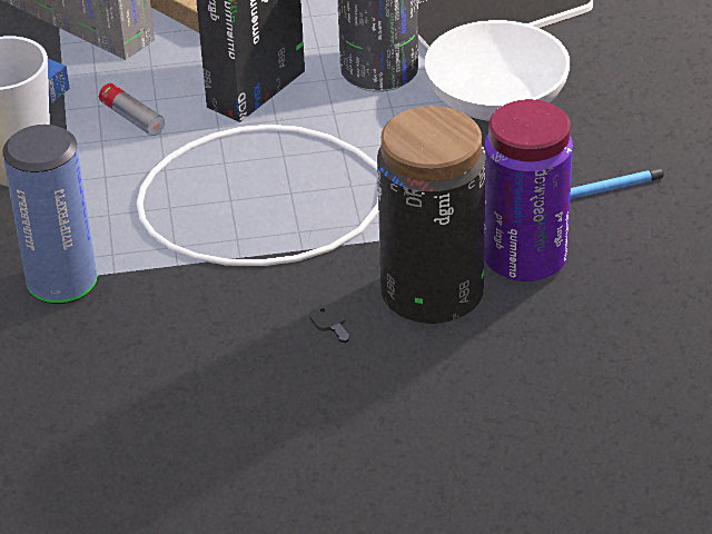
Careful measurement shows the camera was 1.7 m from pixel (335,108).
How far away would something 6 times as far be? 10.2 m
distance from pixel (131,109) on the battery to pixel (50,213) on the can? 0.23 m
